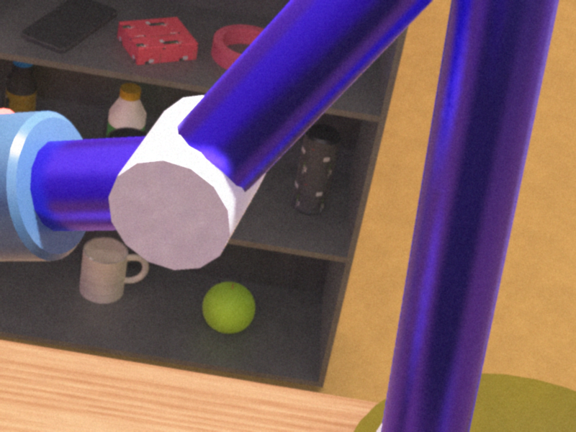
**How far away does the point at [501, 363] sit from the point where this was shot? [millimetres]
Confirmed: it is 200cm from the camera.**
2000

